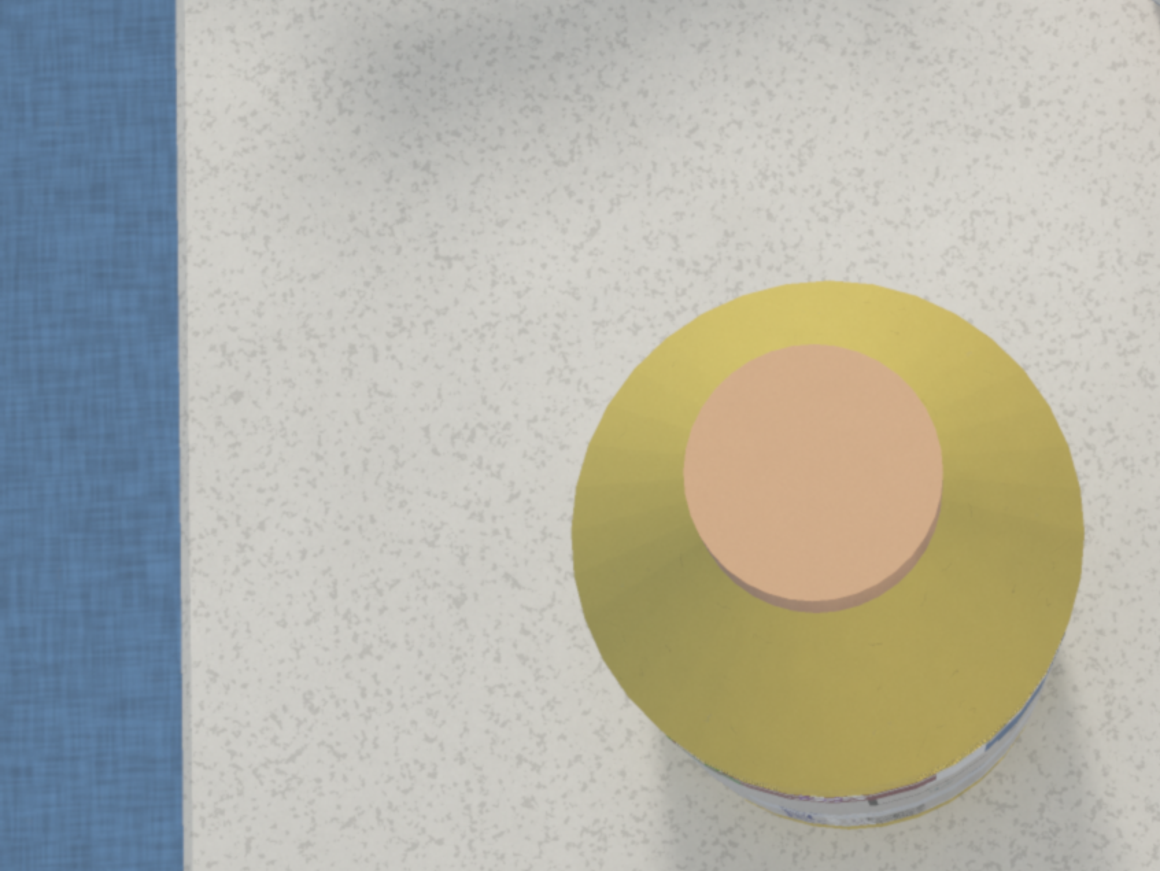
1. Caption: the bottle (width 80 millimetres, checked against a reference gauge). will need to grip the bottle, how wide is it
80 millimetres
